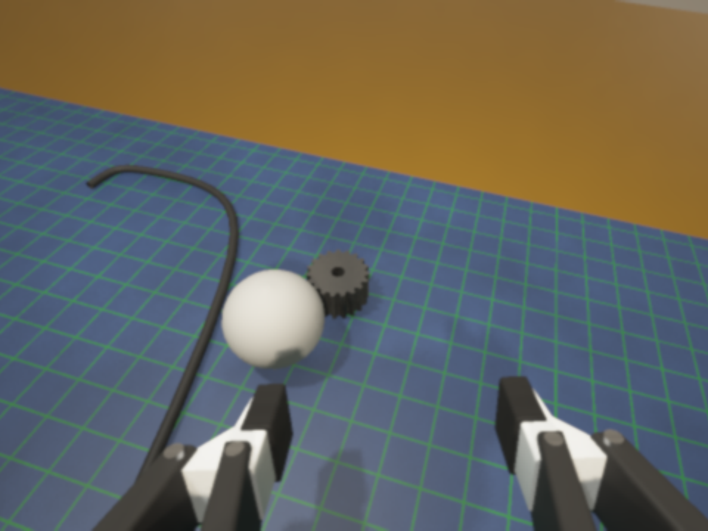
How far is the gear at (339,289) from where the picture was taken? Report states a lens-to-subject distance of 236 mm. 236 mm.
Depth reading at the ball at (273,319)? Approximately 195 mm.
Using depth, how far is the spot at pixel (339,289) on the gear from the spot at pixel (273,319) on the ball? Approximately 52 mm.
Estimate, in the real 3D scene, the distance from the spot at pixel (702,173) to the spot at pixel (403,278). Approximately 2542 mm.
